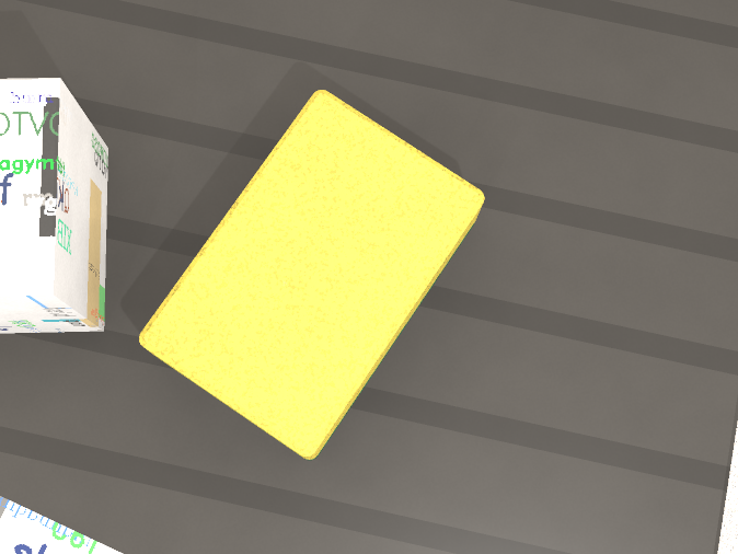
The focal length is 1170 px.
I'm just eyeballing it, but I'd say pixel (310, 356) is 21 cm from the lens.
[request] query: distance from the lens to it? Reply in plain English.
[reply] Along the camera's viewing axis, pixel (310, 356) is 37.8 cm out.
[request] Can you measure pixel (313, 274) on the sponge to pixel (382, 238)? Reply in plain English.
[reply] As the crow flies, pixel (313, 274) on the sponge to pixel (382, 238) is 2.6 cm.
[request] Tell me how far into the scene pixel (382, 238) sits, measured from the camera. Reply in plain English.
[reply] The distance from the camera to pixel (382, 238) is 38.6 cm.
